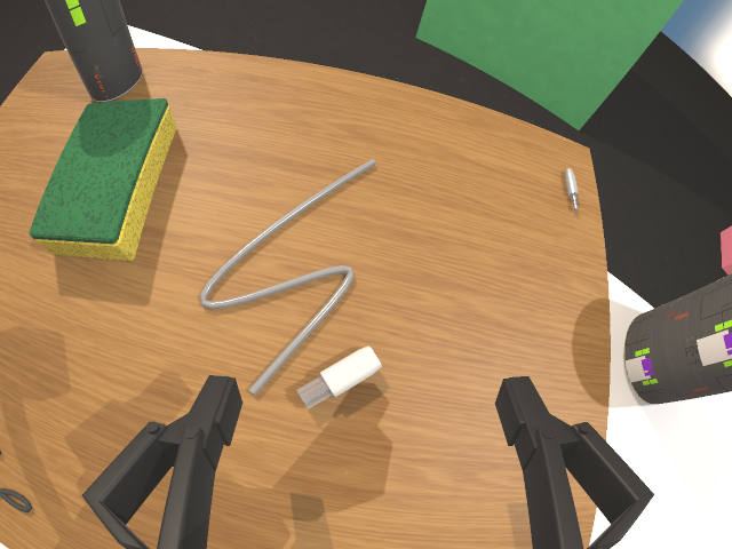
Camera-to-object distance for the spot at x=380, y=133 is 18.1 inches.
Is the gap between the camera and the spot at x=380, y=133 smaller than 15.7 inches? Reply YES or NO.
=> NO
